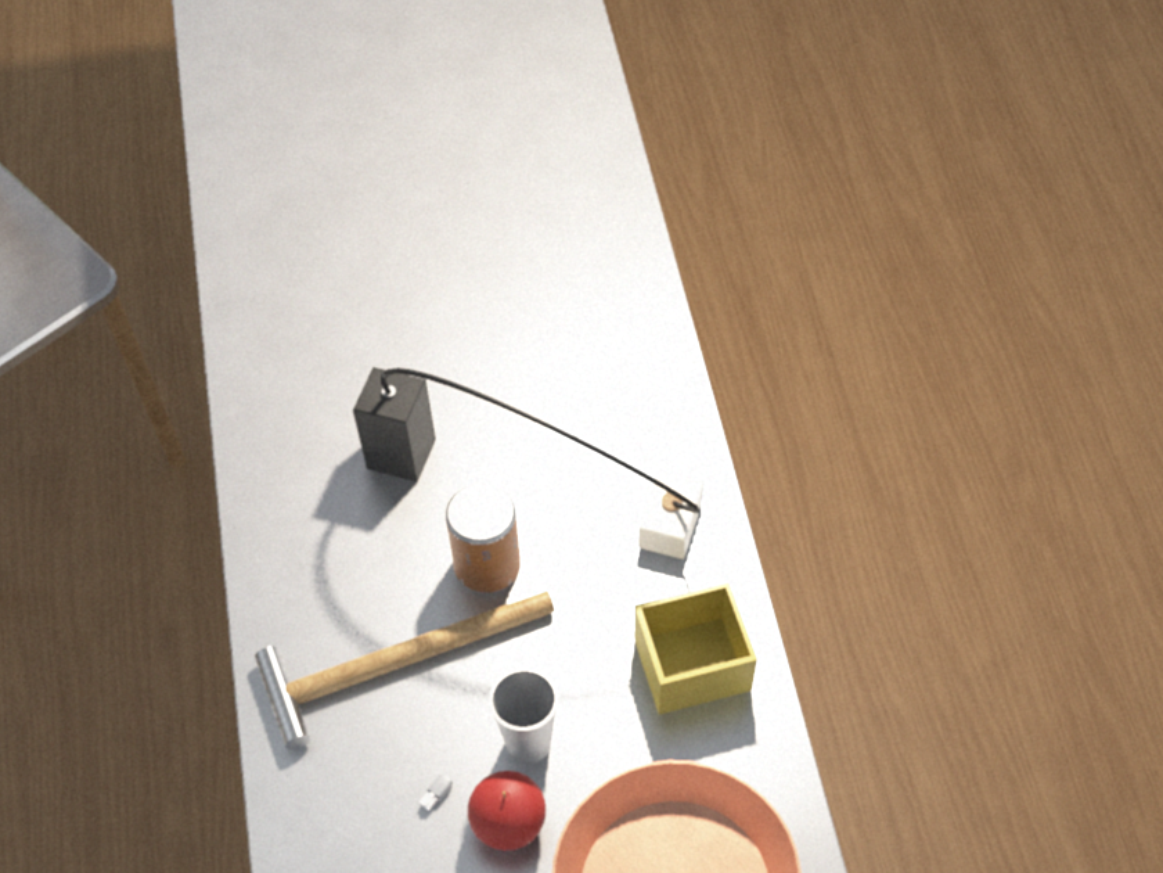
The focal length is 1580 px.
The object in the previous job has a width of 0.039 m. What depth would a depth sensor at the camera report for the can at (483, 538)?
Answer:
The distance from the camera to the can at (483, 538) is 1.62 m.
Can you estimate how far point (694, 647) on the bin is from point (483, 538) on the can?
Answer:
The straight-line distance between point (483, 538) on the can and point (694, 647) on the bin is 0.25 m.
